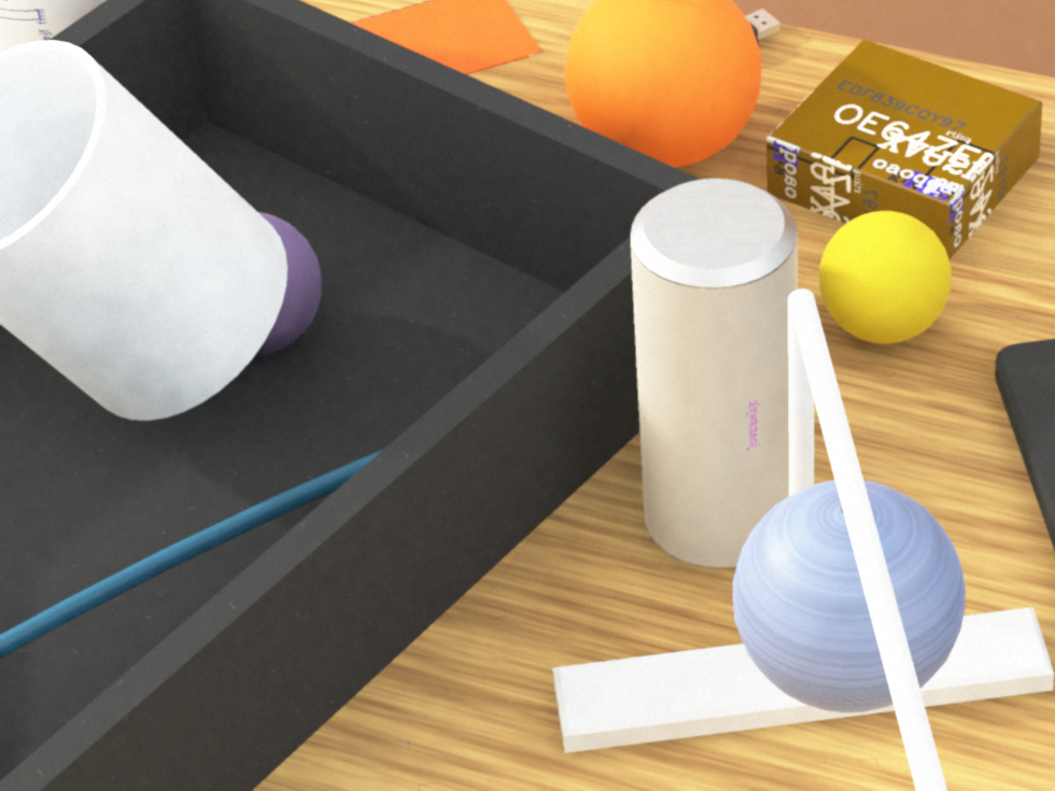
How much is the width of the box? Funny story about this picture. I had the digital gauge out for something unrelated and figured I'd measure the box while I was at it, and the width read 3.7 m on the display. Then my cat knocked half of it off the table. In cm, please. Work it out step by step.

3.7 m can't be right, so I'll go by the picture.
Depth ≈ 124.4 cm
Edges: (795, 109), (1013, 187)
Size in pixels = √((1013 − 795)² + (187 − 109)²) = 232 px
Focal length ≈ 3250 px
Physical size = depth × size in pixels ÷ focal length = 124.4 × 232 ÷ 3250 = 8.9 cm
